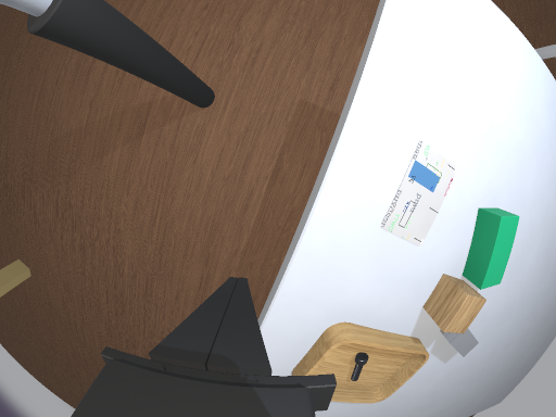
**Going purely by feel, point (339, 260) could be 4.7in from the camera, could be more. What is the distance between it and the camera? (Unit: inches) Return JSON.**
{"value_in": 7.9}

